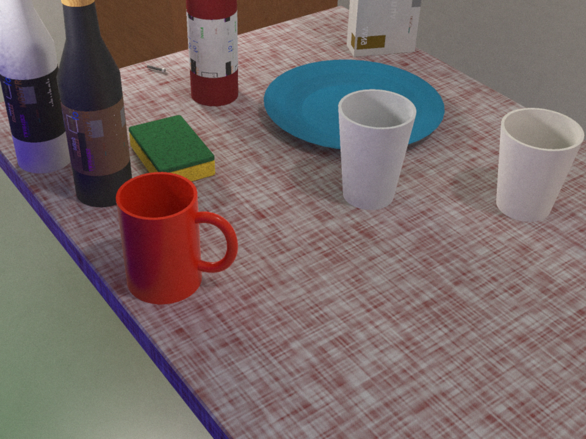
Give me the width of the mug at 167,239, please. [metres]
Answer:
0.098 meters or so.
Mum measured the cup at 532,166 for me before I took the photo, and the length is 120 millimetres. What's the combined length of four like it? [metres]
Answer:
Going by the figure you gave, it's 0.48 meters.
